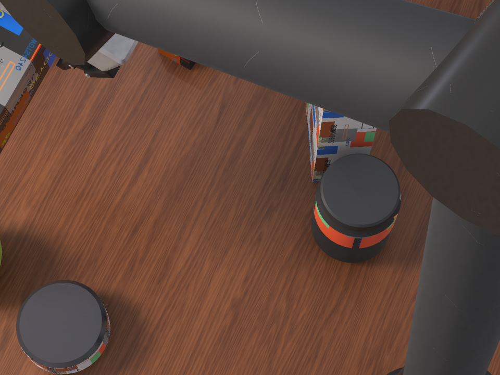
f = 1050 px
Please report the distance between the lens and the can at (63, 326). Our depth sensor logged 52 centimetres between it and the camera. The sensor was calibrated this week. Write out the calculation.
Depth = 52.0 cm (your figure)
There's nothing to calculate: the depth is 52.0 cm.
